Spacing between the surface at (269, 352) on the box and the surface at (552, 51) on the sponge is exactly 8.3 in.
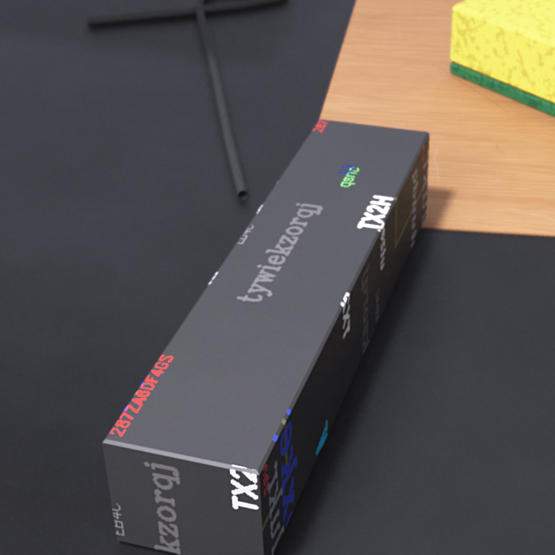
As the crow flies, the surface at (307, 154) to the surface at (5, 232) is 4.1 in.
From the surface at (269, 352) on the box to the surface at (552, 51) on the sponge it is 8.3 in.
